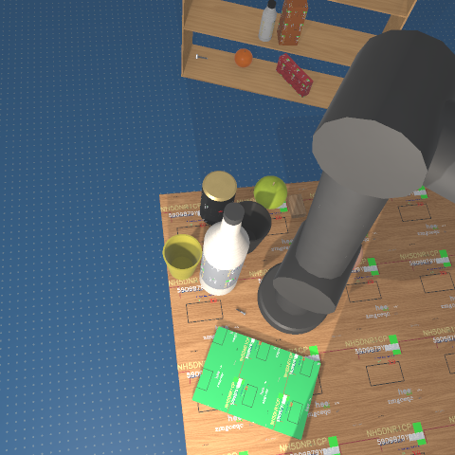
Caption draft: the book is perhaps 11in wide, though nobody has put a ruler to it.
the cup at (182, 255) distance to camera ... 39.9in
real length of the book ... 8in
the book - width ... 5.4in
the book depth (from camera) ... 36.4in
